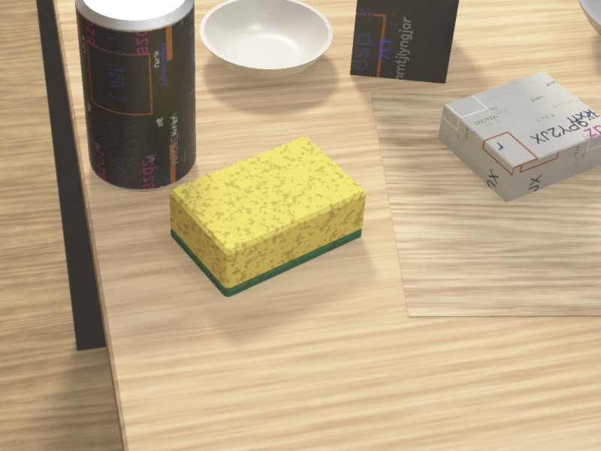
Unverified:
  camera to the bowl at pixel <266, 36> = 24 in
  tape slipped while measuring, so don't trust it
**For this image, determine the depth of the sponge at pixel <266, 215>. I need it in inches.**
25.4 in.

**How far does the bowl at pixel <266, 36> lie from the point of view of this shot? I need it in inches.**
32.8 in.

